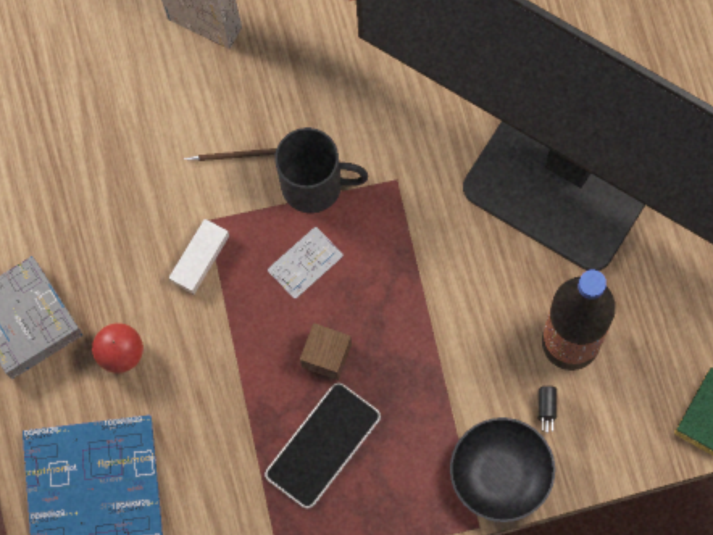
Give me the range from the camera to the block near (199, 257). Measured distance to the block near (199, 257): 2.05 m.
2.05 m
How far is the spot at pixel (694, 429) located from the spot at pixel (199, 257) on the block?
0.55 m
